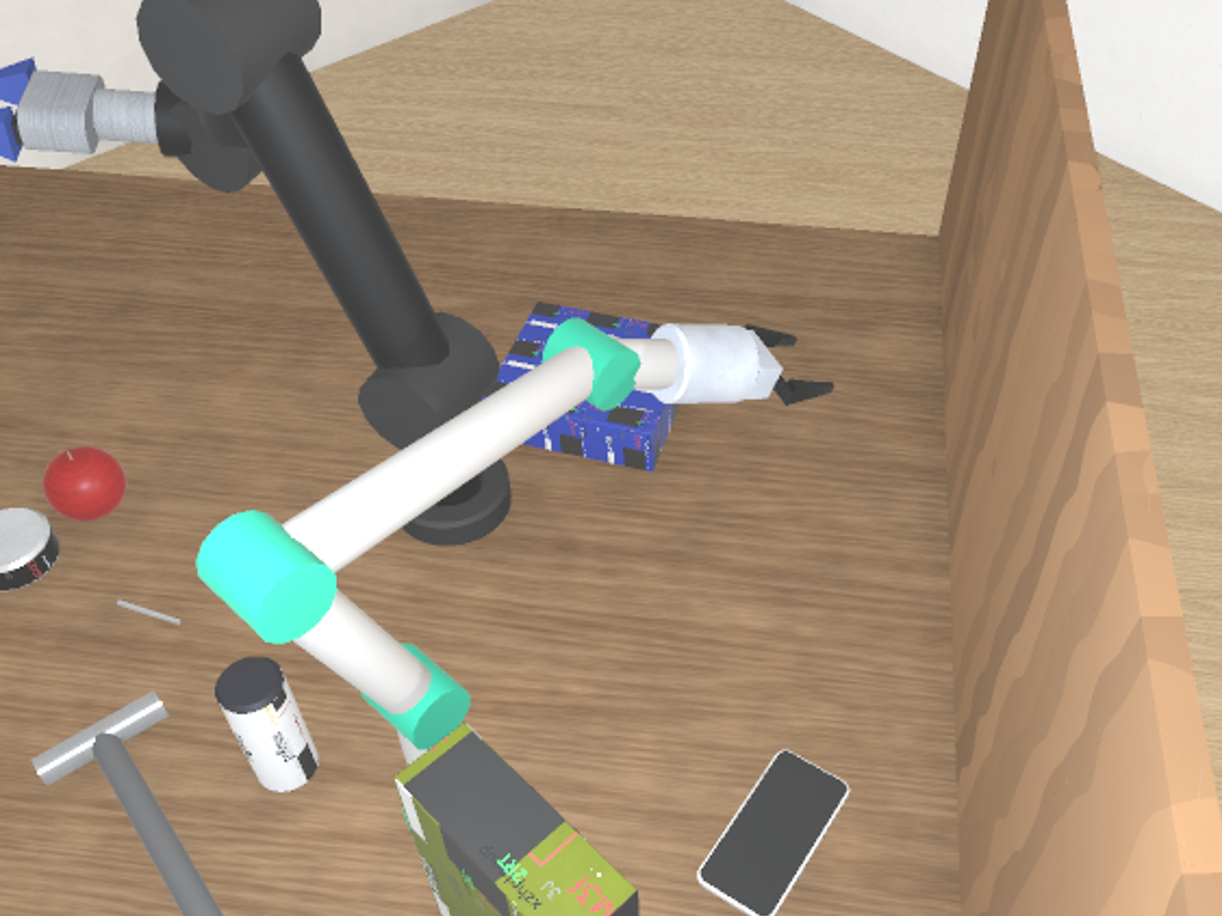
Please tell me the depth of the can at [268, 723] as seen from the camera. ~92.9 centimetres.
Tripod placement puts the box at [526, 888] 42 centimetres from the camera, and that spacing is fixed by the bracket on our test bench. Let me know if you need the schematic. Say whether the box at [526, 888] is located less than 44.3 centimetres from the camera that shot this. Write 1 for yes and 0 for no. 1
